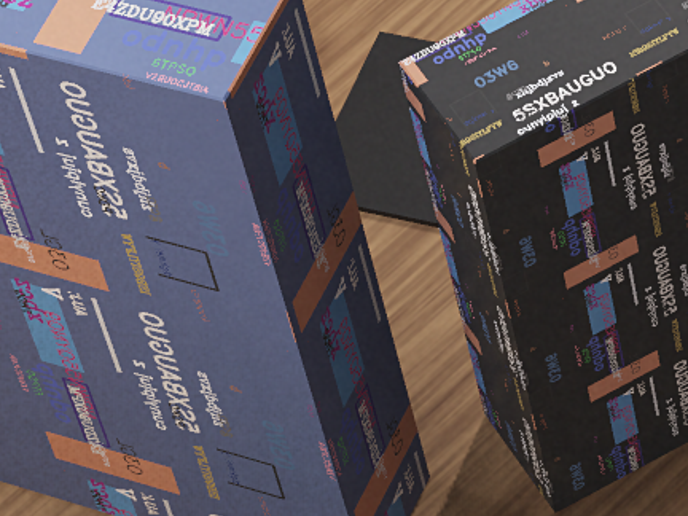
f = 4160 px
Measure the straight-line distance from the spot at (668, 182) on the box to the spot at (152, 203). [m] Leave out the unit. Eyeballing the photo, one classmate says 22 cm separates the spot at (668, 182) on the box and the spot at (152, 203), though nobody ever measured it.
0.19
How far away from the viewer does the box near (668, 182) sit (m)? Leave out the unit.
1.48
